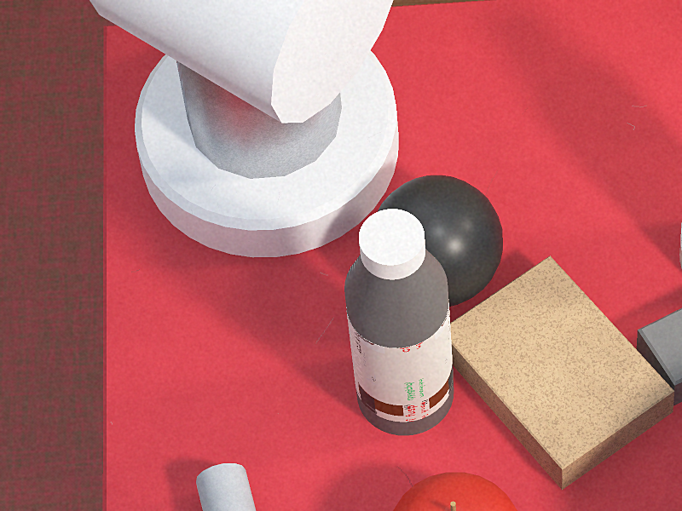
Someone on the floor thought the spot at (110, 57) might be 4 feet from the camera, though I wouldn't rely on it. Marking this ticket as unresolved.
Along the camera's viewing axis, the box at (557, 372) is 5 feet out.
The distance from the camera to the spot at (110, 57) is 5 feet.
